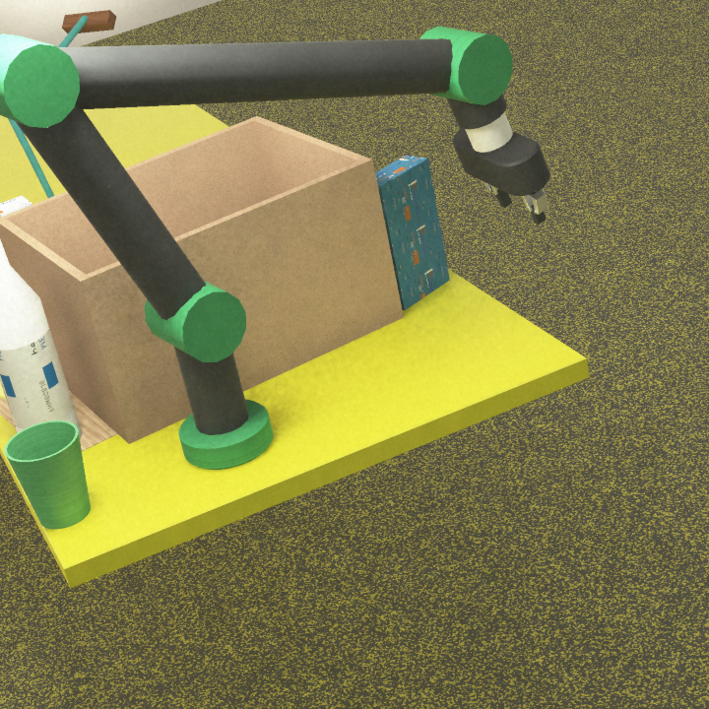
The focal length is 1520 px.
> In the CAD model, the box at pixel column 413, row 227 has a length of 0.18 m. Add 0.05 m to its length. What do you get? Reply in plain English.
It works out to 0.23 m.
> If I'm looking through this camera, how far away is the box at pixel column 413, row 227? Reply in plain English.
That's 1.91 m.
